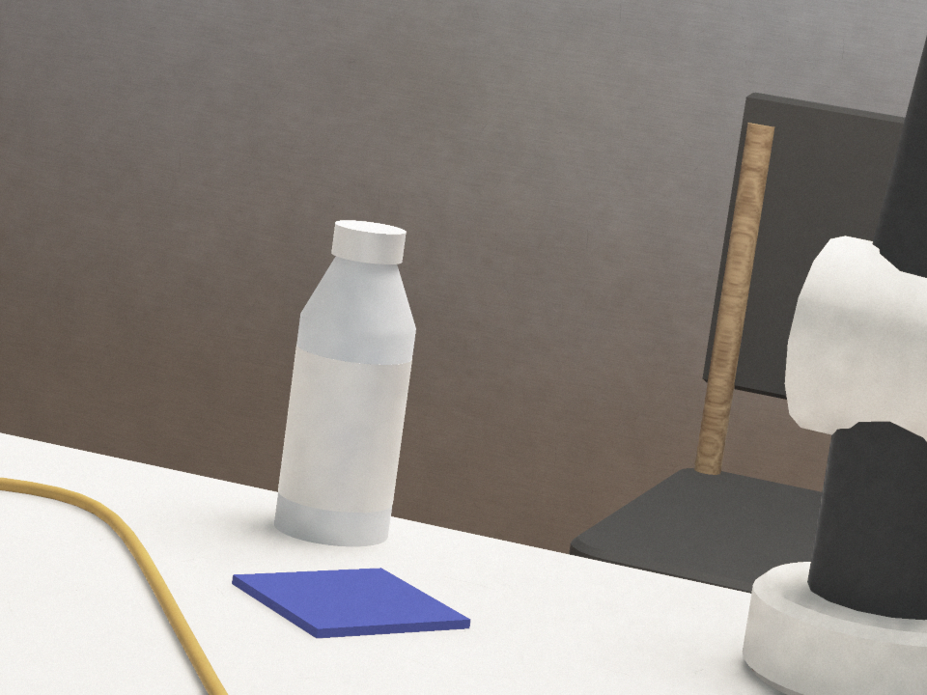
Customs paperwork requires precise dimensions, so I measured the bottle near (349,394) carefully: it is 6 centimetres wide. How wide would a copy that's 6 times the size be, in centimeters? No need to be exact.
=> 36
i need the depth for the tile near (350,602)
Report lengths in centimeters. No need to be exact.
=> 121
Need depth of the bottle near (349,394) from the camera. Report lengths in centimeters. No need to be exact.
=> 131
